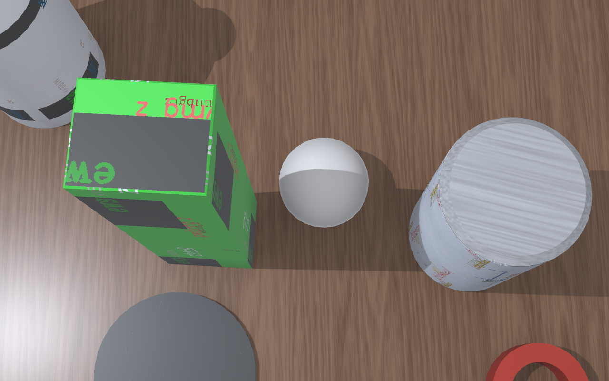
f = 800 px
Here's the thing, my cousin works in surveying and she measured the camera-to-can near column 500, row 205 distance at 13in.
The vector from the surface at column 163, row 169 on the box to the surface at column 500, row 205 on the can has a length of 6in.
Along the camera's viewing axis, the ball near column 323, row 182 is 16in out.
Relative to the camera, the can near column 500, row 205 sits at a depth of 13in.
